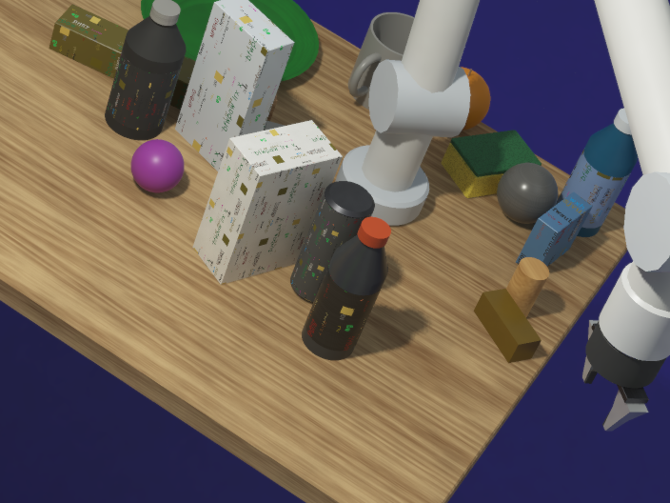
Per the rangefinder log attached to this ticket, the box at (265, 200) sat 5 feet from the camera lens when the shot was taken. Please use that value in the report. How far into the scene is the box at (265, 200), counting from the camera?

5 feet

